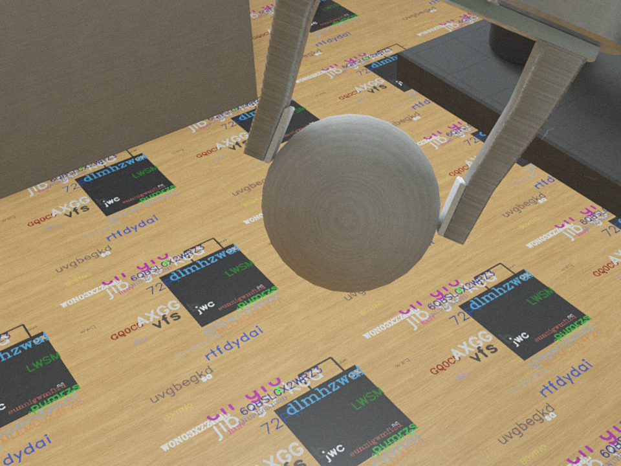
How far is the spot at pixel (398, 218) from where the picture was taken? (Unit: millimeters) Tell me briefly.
It's roughly 307 mm from the lens.
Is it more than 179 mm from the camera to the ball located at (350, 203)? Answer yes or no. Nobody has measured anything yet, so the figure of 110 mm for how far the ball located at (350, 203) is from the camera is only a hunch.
yes
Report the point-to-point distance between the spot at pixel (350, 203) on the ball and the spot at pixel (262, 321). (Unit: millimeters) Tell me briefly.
~1294 mm
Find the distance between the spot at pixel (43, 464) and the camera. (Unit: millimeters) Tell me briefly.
1364 mm.
